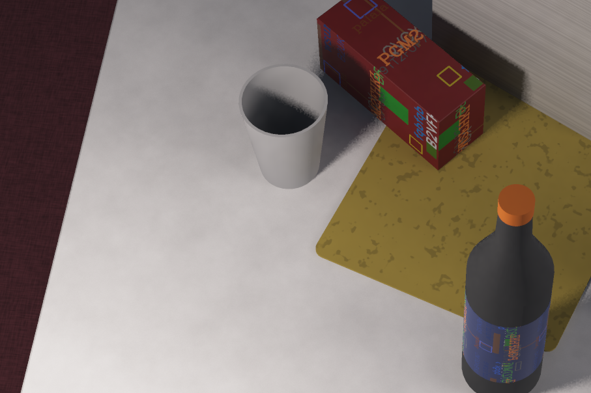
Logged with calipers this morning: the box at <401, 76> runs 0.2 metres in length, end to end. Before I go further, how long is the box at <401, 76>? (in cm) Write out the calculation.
Actual size = 20.0 cm, as given
No estimate is needed, so the answer is 20.0 cm.
